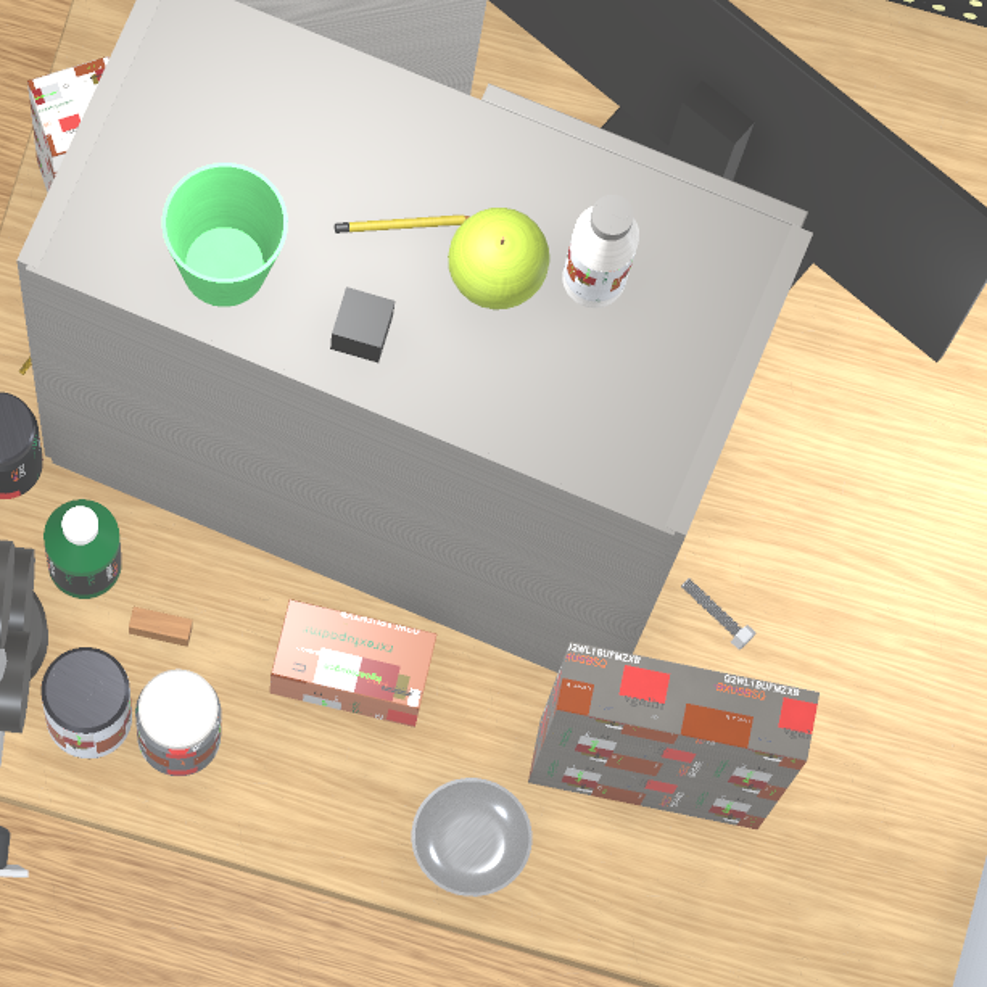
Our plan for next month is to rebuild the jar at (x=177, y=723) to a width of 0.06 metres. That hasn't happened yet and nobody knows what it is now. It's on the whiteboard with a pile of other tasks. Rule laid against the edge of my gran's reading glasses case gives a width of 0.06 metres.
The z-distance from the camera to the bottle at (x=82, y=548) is 3.33 metres.
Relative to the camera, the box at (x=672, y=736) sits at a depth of 3.13 metres.
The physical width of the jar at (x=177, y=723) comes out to 0.07 metres.
